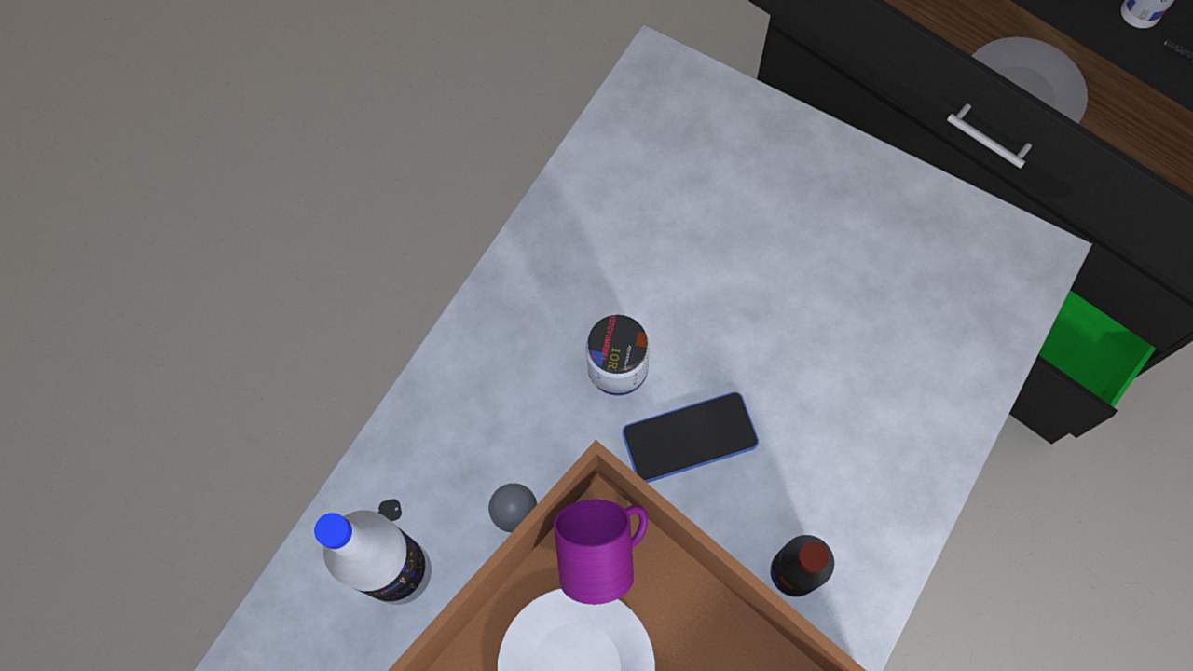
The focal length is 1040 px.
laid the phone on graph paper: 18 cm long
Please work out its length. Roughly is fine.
18 cm.
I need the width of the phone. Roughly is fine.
9 cm.
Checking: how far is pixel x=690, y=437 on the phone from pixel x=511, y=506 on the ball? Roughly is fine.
27 cm.
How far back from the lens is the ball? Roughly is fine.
140 cm.
